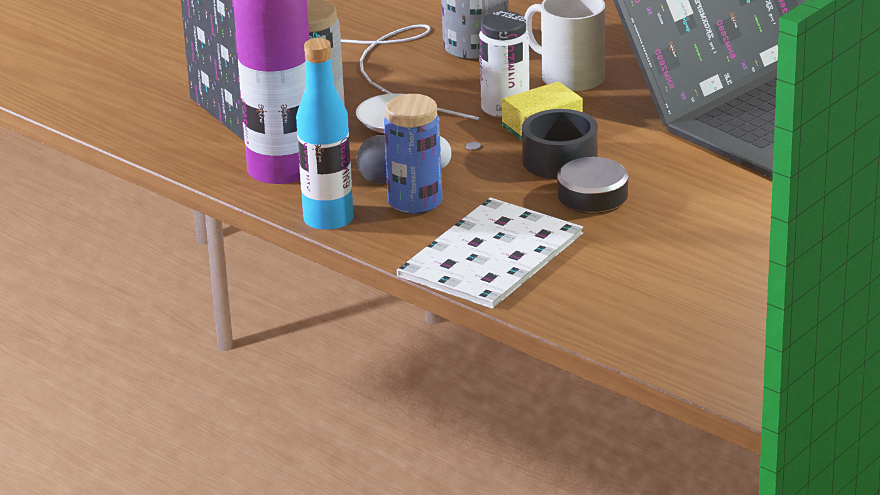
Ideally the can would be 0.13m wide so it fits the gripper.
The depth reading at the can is 2.91m.
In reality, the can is 0.08m wide.
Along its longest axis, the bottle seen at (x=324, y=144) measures 0.24m.
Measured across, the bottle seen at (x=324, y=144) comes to 0.06m.
